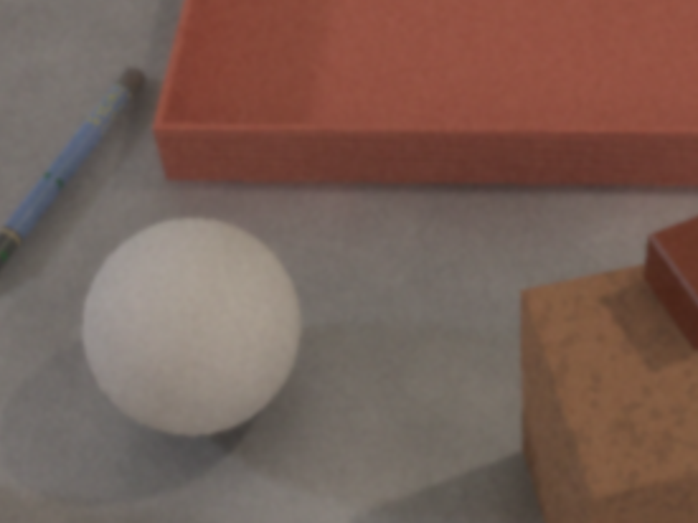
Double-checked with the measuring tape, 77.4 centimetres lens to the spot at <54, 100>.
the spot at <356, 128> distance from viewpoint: 69.2 centimetres
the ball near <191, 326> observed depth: 57.5 centimetres
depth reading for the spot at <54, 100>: 77.4 centimetres
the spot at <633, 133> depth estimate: 67.5 centimetres
